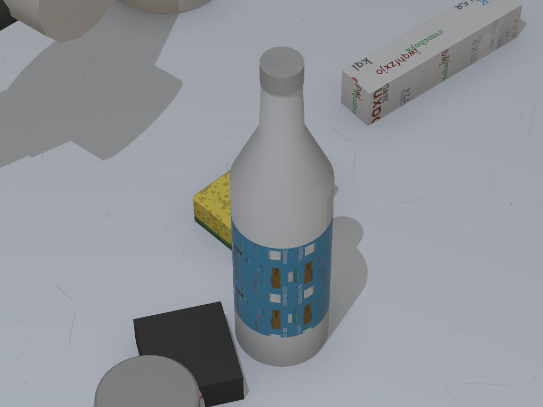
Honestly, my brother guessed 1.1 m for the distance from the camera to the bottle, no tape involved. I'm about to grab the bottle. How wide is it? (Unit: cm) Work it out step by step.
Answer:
Distance ≈ 111.7 cm
Edge pixels: (230, 206), (333, 206)
Size in the image = 333 - 230 = 103 px
Focal length ≈ 1540 px
Physical size = distance · size in the image / focal length = 111.7 · 103 / 1540 = 7.5 cm
